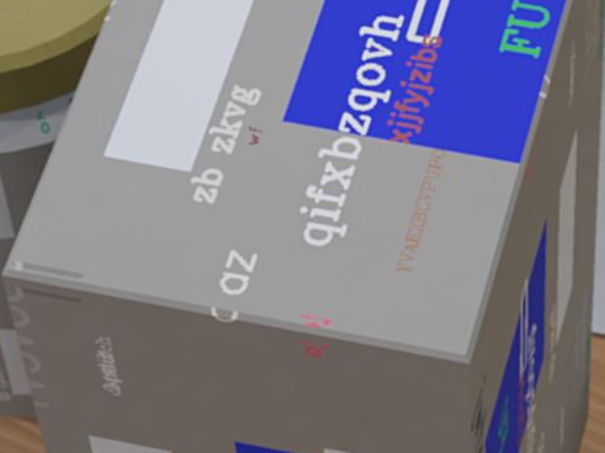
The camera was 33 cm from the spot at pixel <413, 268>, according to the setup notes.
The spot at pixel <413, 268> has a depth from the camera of 33 cm.
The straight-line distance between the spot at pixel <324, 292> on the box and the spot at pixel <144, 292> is 2.1 cm.
